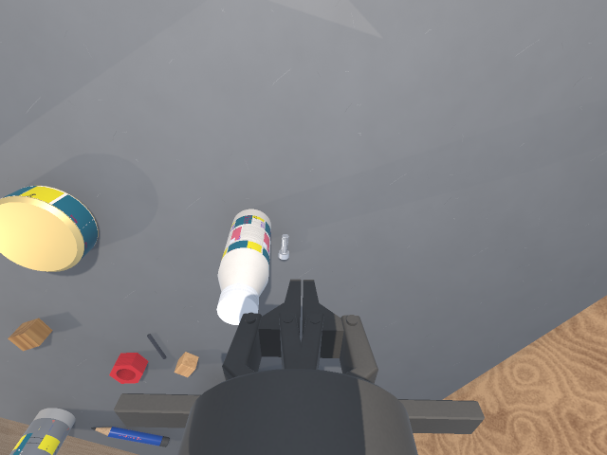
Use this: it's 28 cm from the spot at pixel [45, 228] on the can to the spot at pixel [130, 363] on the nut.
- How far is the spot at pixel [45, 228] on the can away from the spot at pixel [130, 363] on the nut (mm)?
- 280 mm.
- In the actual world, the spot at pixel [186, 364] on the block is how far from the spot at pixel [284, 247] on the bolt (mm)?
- 290 mm.
